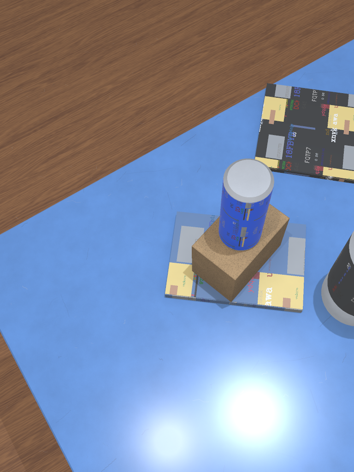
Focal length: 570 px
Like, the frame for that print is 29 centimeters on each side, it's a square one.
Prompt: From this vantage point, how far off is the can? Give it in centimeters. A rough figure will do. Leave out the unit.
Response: 58

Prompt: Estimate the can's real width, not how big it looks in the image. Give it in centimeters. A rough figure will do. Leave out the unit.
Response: 5

